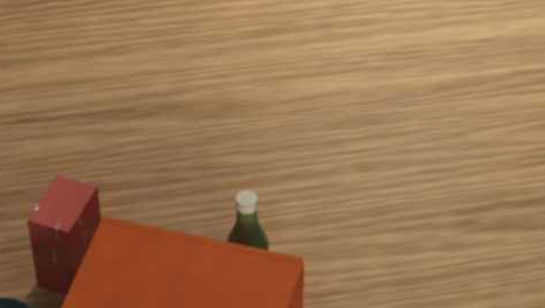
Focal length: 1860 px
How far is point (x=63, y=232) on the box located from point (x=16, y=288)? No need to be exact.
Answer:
0.2 metres
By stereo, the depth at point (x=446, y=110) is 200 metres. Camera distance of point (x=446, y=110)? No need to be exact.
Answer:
It looks closer to 3.1 metres, so I'd double-check that 200 metres.
